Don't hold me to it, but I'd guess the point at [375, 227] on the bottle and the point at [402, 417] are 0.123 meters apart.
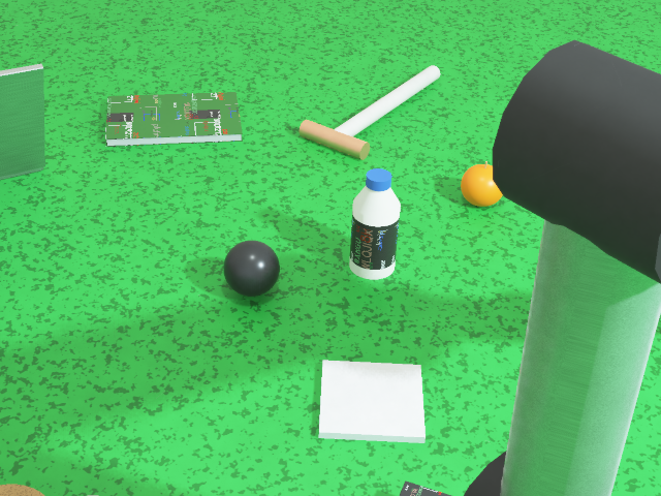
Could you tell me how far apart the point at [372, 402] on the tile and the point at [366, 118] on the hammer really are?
0.595 meters.

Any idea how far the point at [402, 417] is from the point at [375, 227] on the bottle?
0.253 meters.

